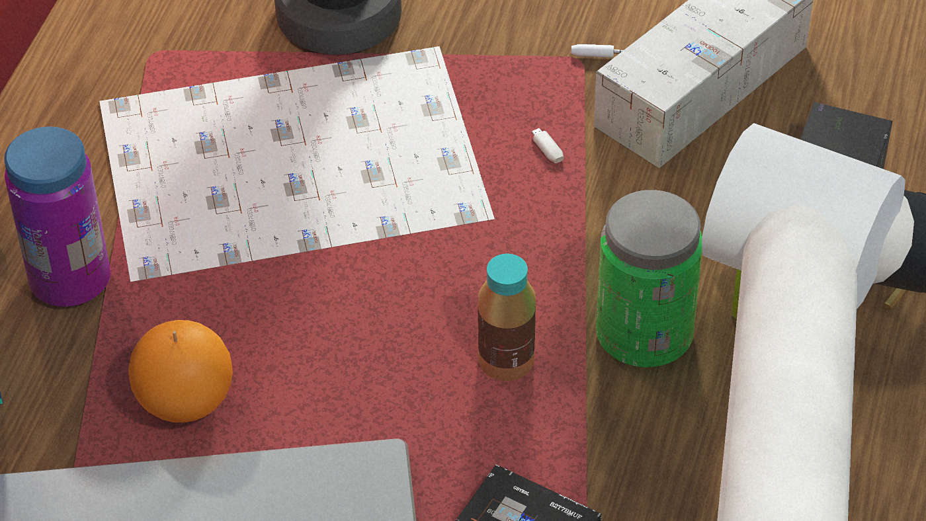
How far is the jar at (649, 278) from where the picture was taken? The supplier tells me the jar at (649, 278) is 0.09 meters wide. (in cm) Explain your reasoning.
Physical size ~ 9.0 cm, as given
Edges: (598, 275), (699, 281)
Size in pixels = sqrt((699 - 598)**2 + (281 - 275)**2) = 101 px
Focal length ~ 2290 px
Depth = focal length * physical size / size in pixels = 2290 * 9.0 / 101 = 204.1 cm
